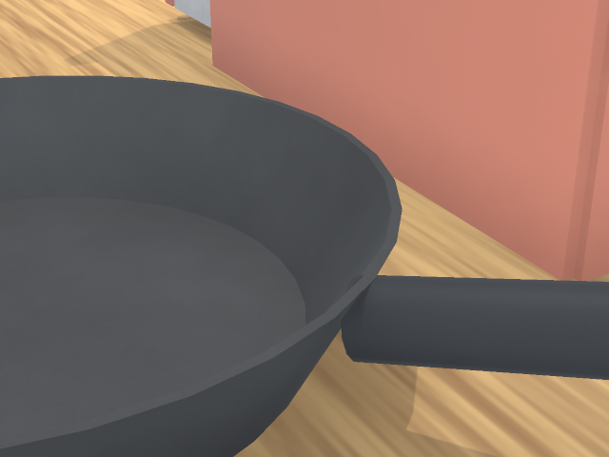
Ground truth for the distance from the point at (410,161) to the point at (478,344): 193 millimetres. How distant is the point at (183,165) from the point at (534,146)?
138 millimetres.
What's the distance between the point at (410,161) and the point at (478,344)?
193 millimetres.
